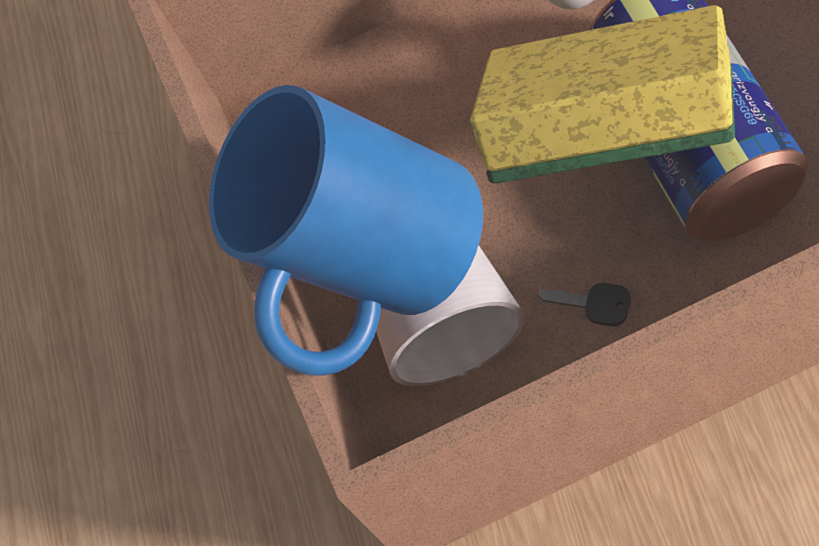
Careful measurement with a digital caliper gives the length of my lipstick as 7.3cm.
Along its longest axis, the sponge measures 11.5cm.
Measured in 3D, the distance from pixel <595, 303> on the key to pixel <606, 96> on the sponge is 12.6cm.
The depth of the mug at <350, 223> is 49.9cm.
